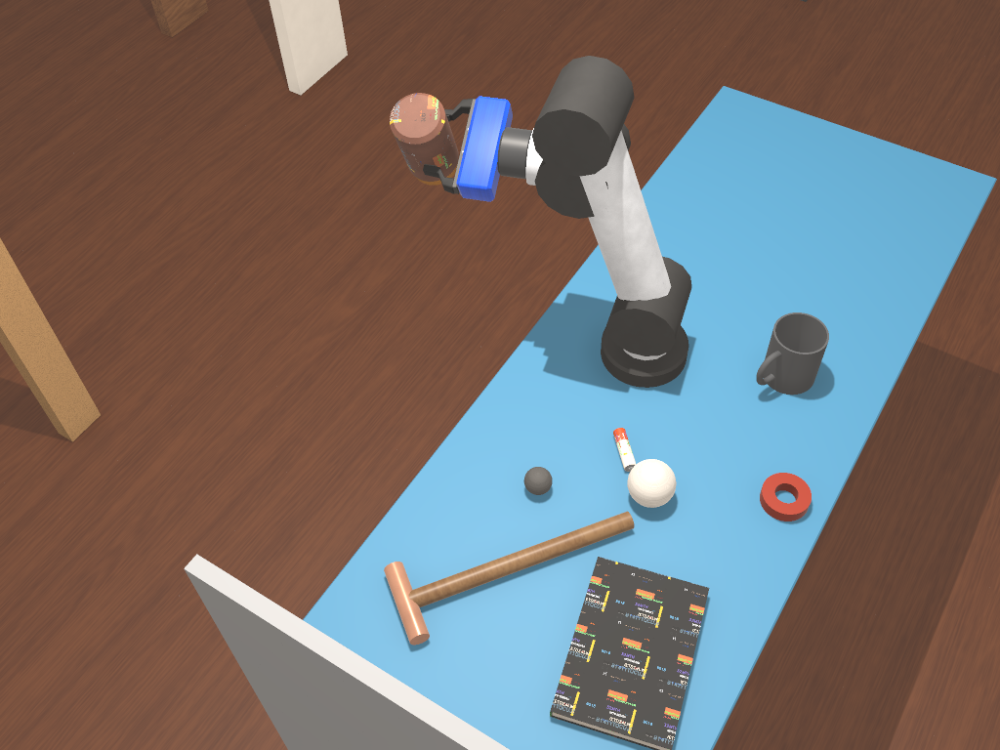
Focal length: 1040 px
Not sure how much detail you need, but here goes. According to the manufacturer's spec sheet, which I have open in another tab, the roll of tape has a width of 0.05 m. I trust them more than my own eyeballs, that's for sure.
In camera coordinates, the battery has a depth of 1.11 m.
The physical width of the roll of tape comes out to 0.05 m.
